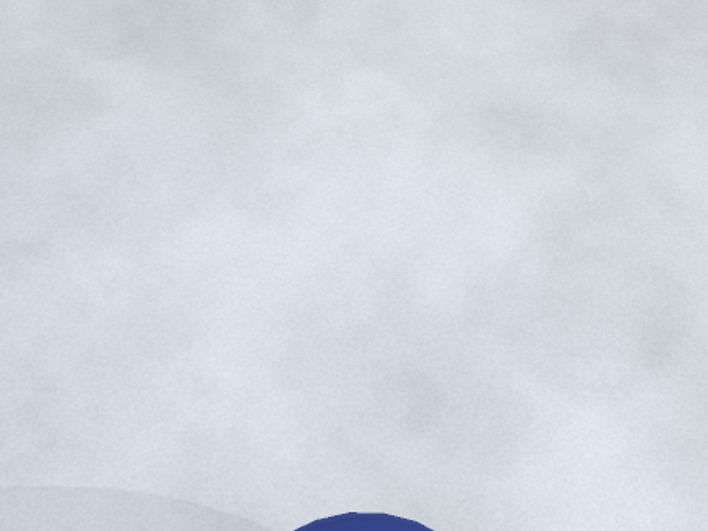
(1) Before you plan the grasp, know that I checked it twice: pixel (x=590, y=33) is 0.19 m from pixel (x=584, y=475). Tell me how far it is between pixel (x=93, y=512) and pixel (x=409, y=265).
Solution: It comes to 0.131 m.
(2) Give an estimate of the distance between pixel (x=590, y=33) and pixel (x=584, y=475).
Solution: According to the information above, 0.19 m.
